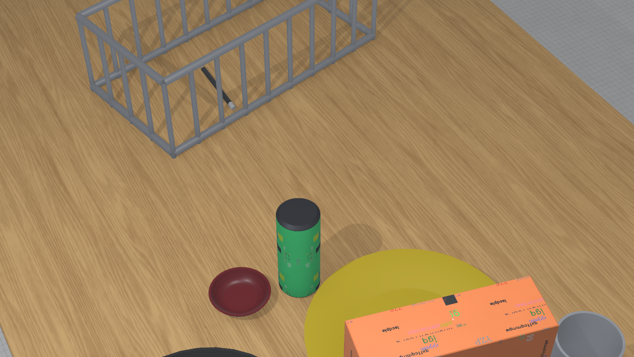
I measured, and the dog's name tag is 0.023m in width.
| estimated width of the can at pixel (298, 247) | 0.051m |
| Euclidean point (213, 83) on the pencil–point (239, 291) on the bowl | 0.41m |
